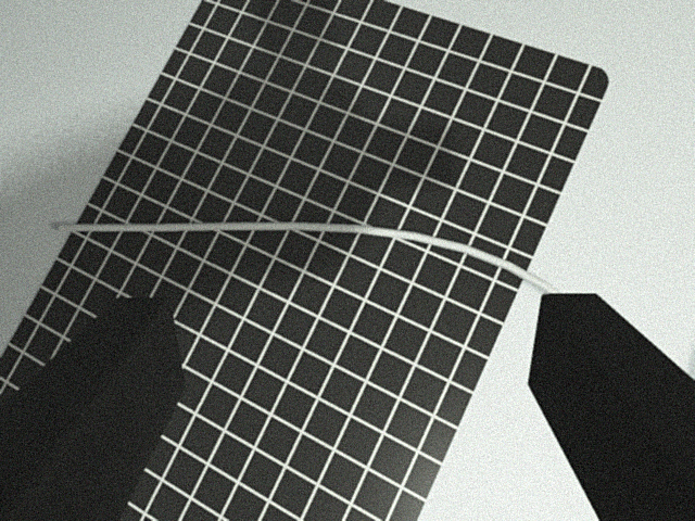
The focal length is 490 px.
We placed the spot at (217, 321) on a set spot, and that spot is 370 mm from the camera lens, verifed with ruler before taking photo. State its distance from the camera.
Measured from the camera, the spot at (217, 321) is 370 mm away.
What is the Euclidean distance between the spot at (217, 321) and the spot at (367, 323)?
The segment joining the spot at (217, 321) and the spot at (367, 323) has a length of 113 mm.
